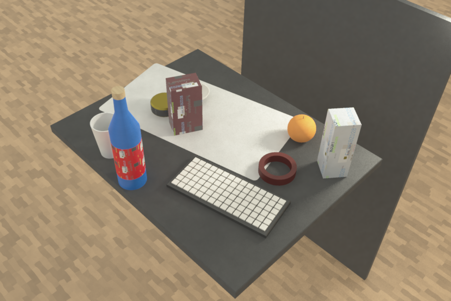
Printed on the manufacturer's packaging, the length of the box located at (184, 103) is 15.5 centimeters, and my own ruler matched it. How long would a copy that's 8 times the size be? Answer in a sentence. That comes to 124 centimeters.
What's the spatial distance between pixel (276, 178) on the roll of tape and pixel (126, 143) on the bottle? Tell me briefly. 36 centimeters
